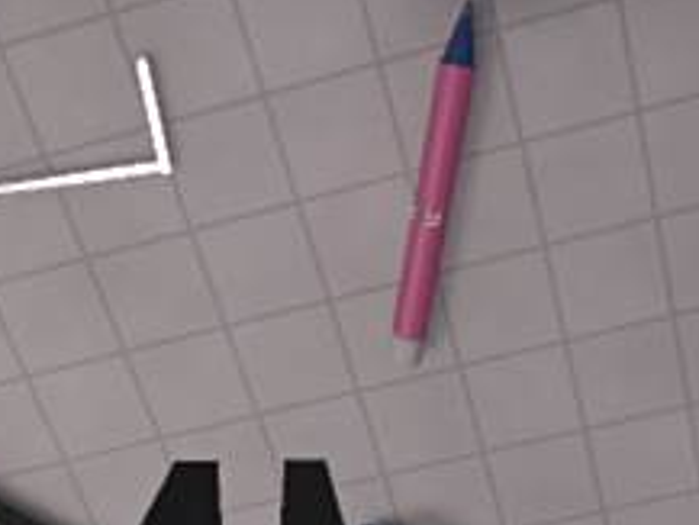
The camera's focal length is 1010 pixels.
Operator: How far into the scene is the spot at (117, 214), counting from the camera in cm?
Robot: I'd say 26.7cm.
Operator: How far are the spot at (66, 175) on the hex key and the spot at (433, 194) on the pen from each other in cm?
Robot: Approximately 9.4cm.
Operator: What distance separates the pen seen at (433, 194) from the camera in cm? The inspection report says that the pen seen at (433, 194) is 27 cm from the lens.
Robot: That's 27cm.
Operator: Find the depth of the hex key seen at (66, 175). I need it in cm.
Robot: 27.4cm from the camera.
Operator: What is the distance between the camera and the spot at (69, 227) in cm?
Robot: 28.3cm from the camera.
